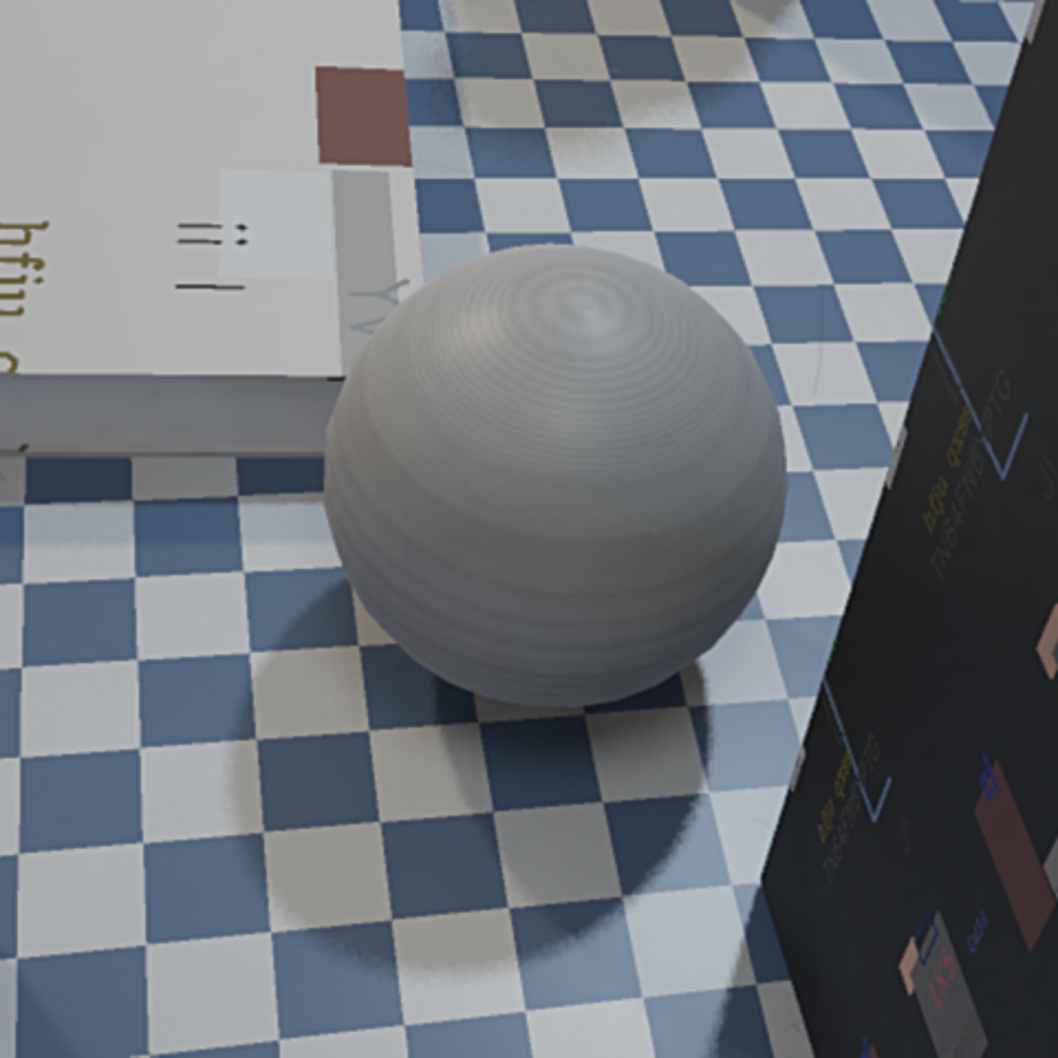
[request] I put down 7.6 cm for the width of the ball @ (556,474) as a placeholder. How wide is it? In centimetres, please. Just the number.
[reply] 5.4
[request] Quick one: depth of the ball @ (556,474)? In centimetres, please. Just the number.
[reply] 22
